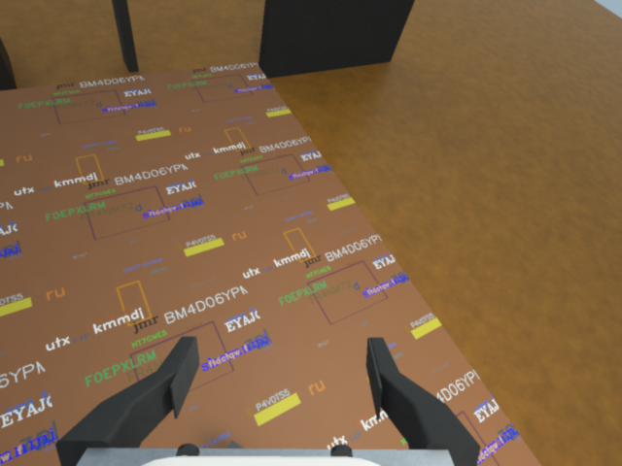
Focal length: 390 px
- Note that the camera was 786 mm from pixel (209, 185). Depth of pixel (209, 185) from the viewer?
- 786 mm
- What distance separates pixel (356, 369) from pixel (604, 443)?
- 1657 mm
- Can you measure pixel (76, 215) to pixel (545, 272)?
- 2218 mm
